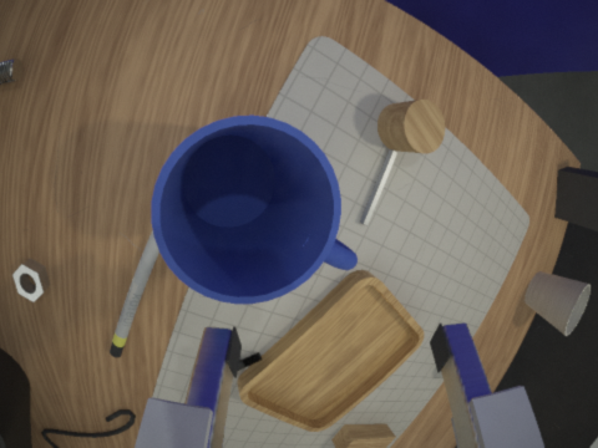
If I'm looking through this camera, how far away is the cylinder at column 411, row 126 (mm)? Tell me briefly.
Estimated at 181 millimetres.
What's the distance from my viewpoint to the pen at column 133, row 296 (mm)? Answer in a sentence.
It's 181 millimetres away.
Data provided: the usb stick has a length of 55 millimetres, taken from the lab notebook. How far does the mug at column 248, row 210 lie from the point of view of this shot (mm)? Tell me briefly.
Depth: 195 millimetres.
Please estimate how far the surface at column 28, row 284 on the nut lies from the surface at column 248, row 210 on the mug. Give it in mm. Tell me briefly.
Estimated: 184 millimetres.
